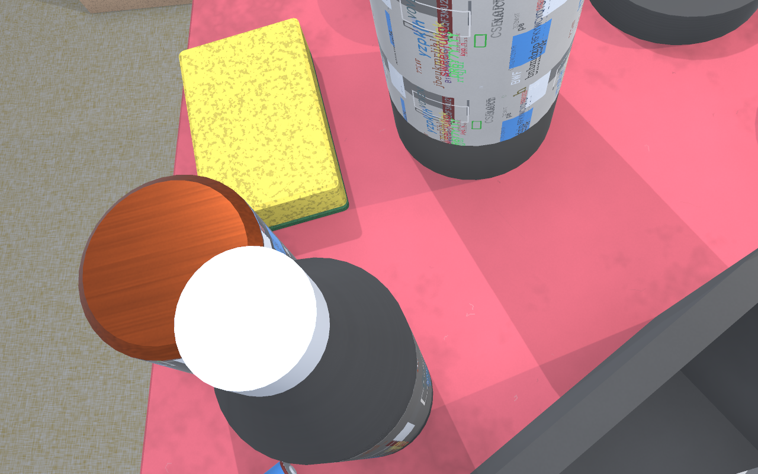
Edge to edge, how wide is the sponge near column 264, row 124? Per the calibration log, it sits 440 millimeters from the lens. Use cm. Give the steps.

Depth ≈ 44.0 cm (your figure)
Opposite edges: (193, 147), (326, 113)
Span in pixels = √((326 − 193)² + (147 − 113)²) = 137 px
Focal length ≈ 610 px
Physical span = depth × span in pixels / focal length = 44.0 × 137 / 610 = 9.9 cm
